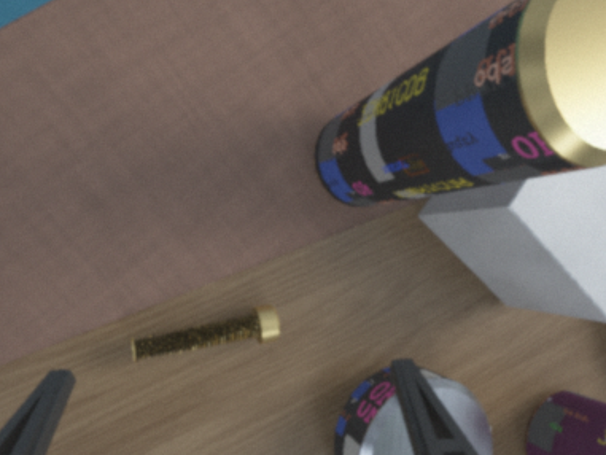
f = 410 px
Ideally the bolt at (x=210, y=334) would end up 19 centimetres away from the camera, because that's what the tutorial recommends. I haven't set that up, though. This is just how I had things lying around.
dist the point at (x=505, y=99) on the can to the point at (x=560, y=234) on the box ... 12.1 centimetres
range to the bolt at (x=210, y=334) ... 18.9 centimetres
